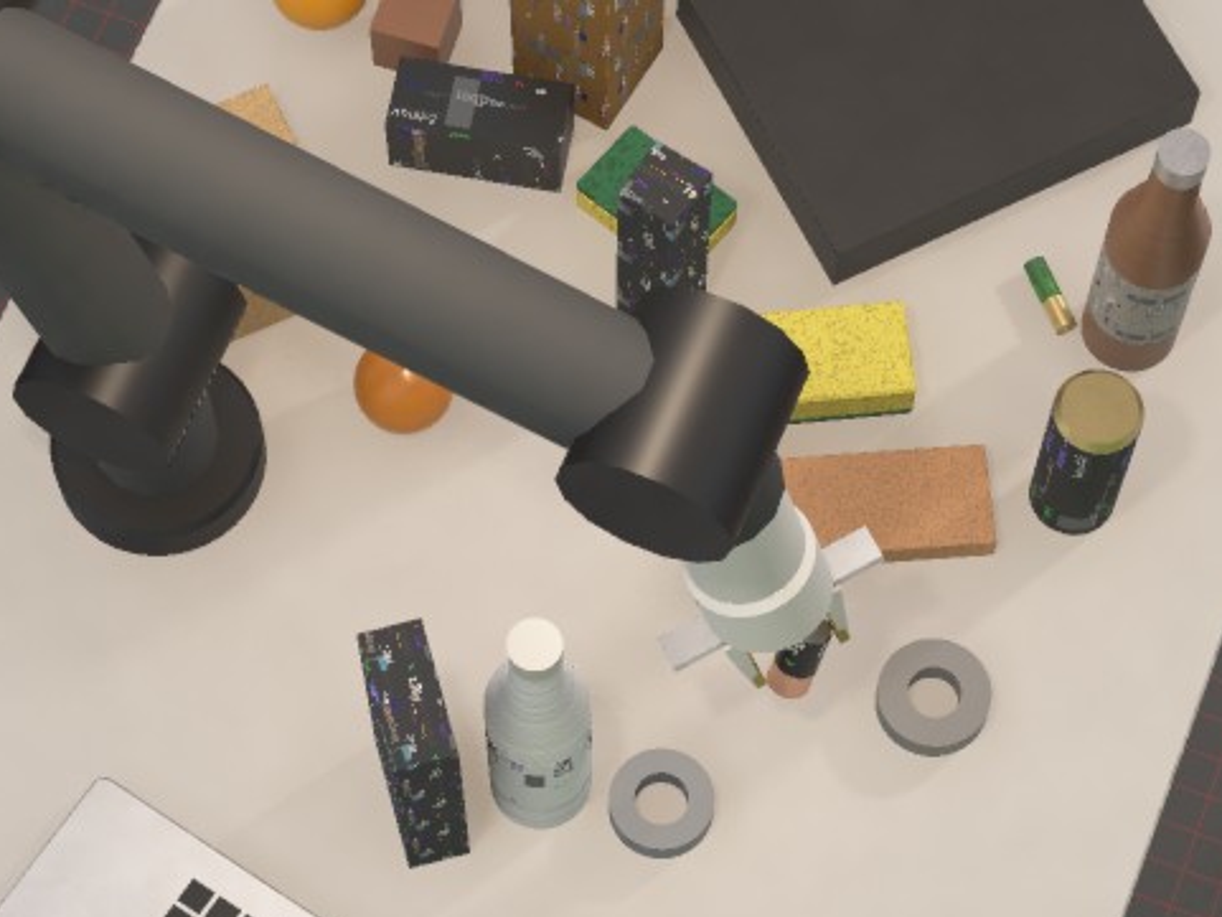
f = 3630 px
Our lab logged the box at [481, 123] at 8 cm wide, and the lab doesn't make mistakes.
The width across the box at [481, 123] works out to 8 cm.
